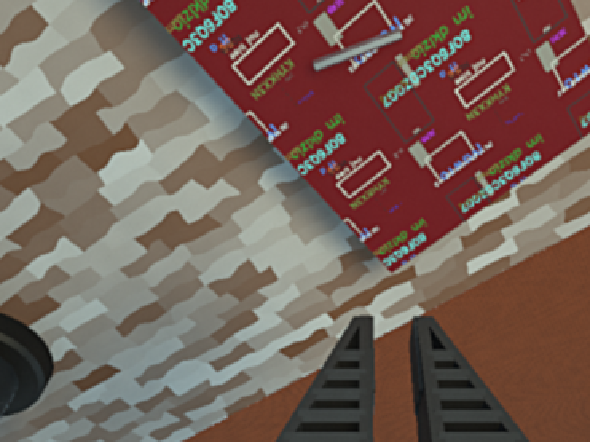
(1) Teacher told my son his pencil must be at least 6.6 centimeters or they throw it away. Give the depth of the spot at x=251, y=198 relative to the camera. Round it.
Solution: Approximately 33 centimeters.
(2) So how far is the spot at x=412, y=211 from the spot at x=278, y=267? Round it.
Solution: Approximately 10 centimeters.
